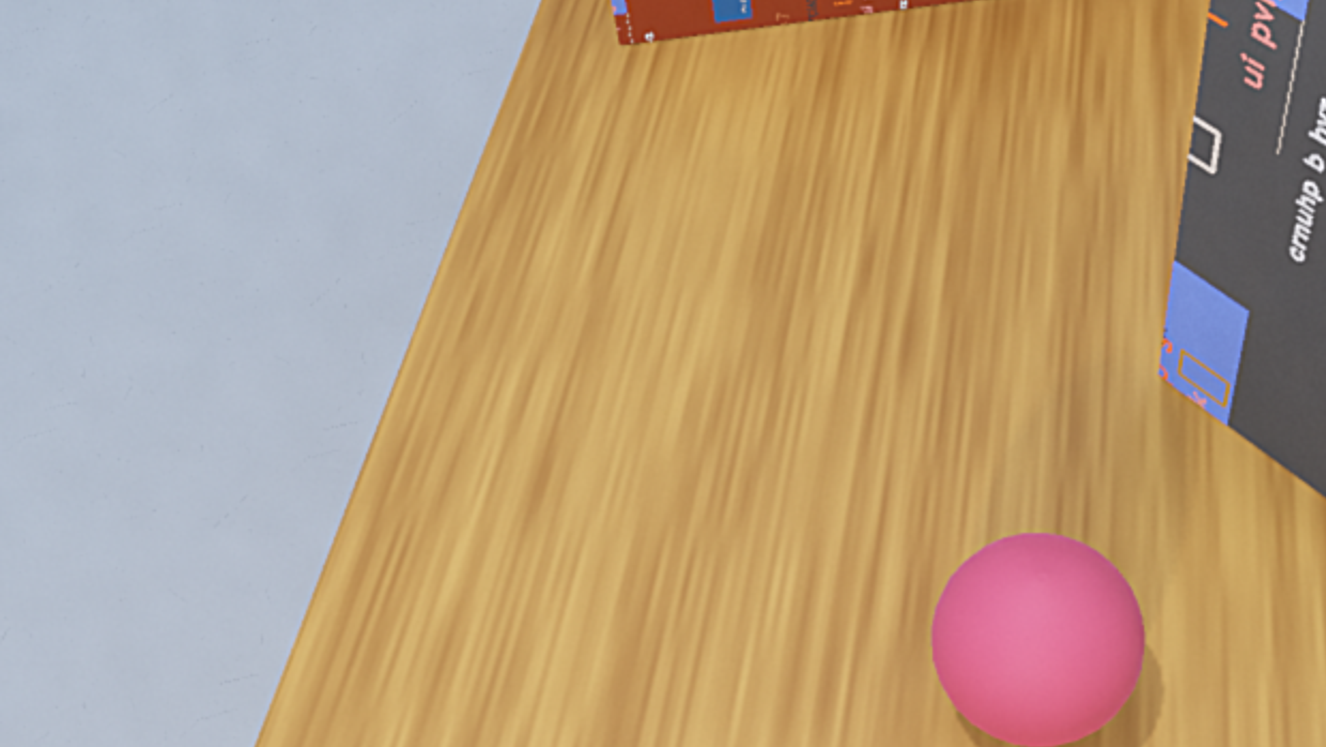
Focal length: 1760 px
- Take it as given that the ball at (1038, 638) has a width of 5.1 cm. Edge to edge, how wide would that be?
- 5.1 cm wide.
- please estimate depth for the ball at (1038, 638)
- The depth is 41.2 cm.
